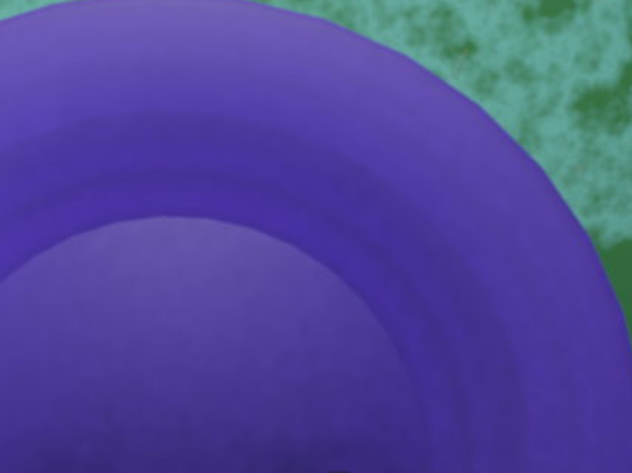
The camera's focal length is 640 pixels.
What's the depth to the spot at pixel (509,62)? about 7.1 in
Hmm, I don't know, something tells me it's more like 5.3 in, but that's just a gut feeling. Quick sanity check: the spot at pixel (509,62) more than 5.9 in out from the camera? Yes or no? yes
